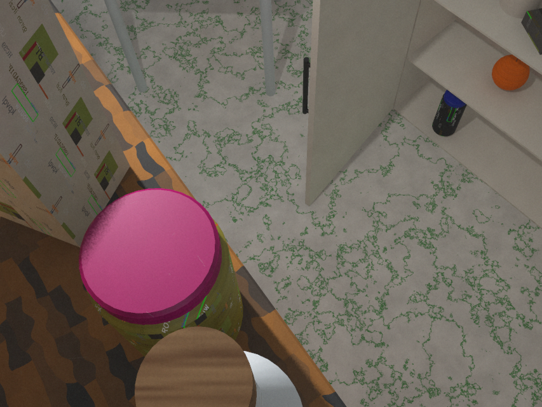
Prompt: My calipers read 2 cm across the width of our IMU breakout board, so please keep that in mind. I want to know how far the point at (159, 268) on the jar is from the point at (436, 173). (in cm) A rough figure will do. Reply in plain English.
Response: It's about 134 cm.

